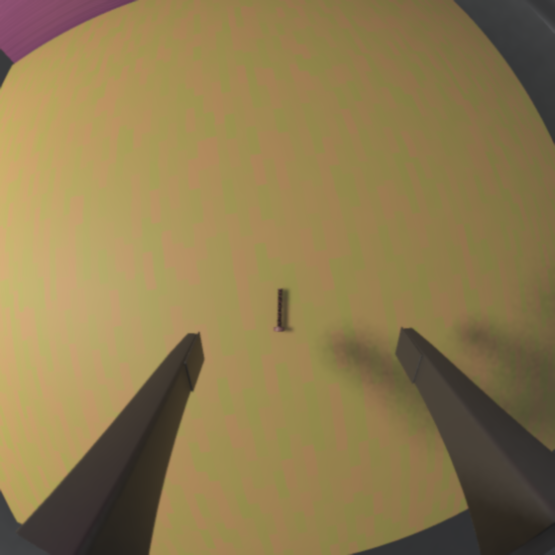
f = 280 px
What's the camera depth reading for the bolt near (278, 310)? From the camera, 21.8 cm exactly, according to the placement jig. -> 21.8 cm
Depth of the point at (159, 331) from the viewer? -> 22 cm
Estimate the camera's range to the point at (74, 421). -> 20.7 cm
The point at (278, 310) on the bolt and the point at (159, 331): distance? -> 10.3 cm
